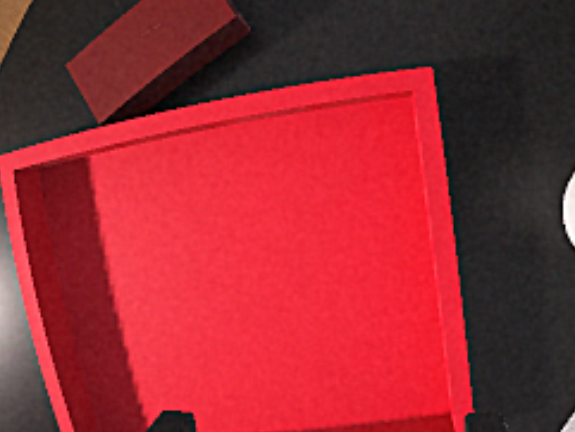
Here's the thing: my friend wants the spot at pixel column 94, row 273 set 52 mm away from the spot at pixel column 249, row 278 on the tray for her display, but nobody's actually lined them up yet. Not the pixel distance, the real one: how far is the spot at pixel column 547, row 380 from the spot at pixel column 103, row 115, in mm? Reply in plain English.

~211 mm

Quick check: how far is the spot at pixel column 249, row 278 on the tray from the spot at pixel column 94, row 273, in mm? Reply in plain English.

Close to 72 mm.

